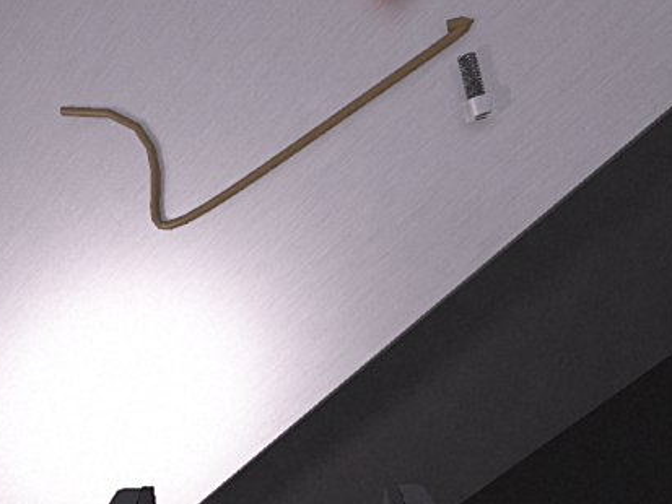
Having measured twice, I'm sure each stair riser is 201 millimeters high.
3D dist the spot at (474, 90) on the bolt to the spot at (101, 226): 233 millimeters
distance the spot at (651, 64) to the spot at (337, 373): 222 millimeters
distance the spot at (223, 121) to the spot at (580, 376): 823 millimeters
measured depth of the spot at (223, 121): 357 millimeters
